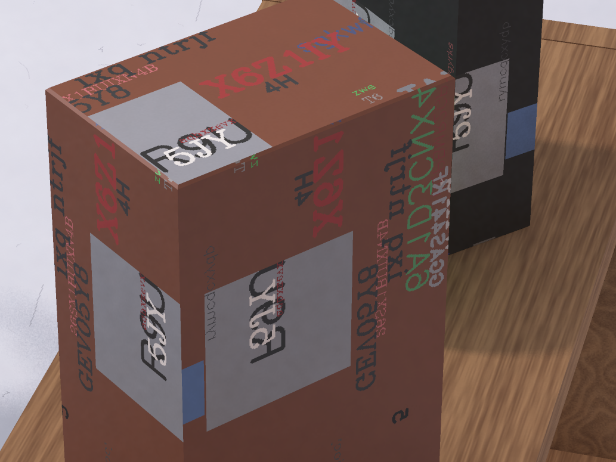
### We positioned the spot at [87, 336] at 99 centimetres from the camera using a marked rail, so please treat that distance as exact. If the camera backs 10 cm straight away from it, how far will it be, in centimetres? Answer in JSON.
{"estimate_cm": 109}

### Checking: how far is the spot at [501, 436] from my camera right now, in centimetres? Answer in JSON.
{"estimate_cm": 113.8}

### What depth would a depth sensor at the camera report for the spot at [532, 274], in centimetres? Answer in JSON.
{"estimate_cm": 123.2}

